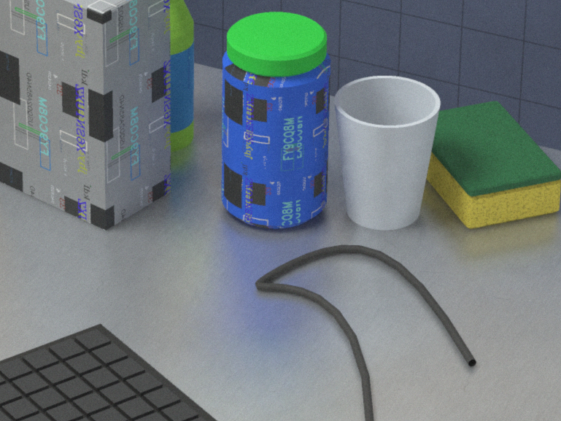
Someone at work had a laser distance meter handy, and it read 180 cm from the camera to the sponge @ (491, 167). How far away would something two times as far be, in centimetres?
360 cm.

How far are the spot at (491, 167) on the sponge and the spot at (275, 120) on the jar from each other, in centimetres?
Approx. 14 cm.

